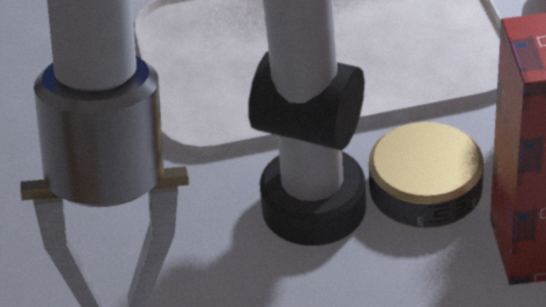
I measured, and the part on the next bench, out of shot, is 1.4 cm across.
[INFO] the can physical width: 8.3 cm
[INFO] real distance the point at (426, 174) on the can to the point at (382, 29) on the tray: 21 cm
